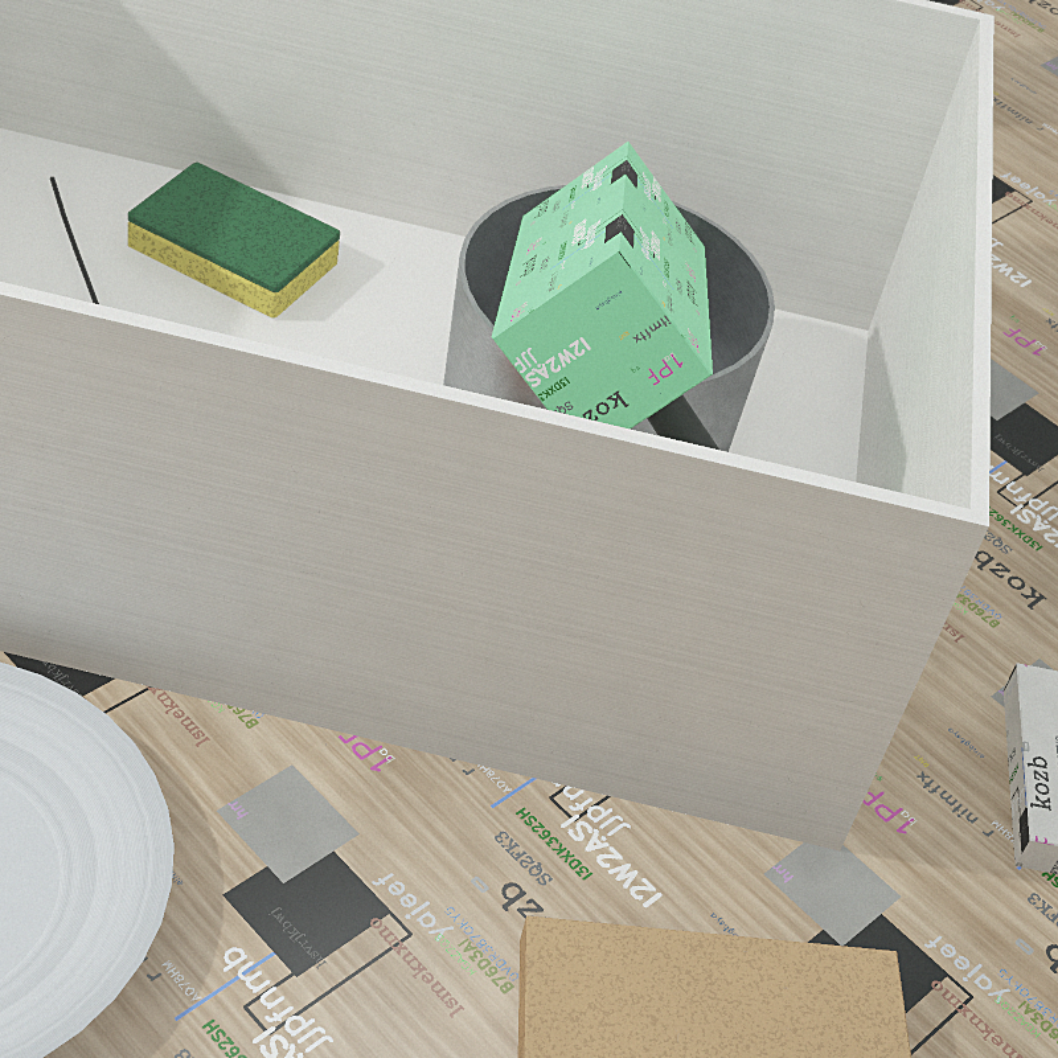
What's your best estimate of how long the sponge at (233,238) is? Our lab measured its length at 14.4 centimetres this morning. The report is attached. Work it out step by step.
Physical size = 14.4 cm (given)
No estimate is needed, so the answer is 14.4 cm.
